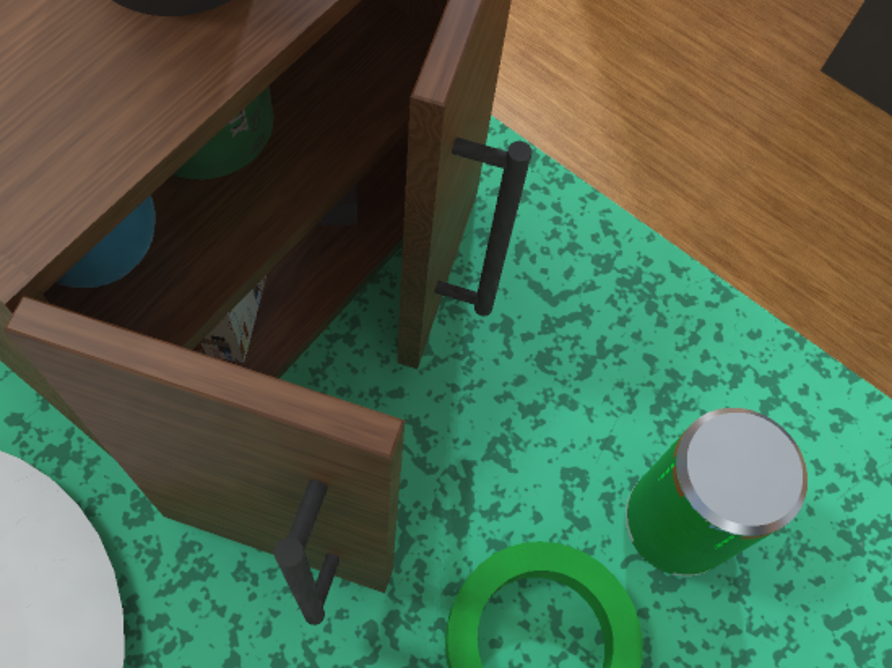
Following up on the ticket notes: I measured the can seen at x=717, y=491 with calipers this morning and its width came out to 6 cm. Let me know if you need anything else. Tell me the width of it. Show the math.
True span ≈ 6.0 cm (as stated)
There's nothing to calculate: the width is 6.0 cm.
